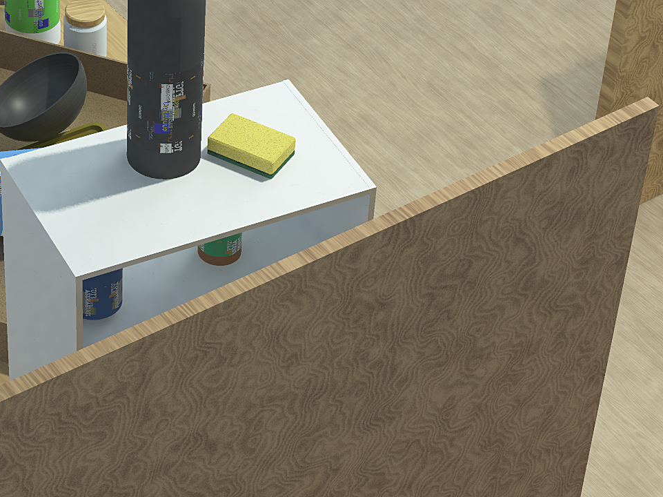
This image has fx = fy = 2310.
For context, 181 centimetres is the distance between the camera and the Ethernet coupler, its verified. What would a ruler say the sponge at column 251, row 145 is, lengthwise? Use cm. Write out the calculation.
Depth ~ 273.0 cm
Edge pixels: (215, 131), (288, 160)
Size in pixels = sqrt((288 - 215)**2 + (160 - 131)**2) = 79 px
True size = depth * size in pixels / focal length = 273.0 * 79 / 2310 = 9.3 cm
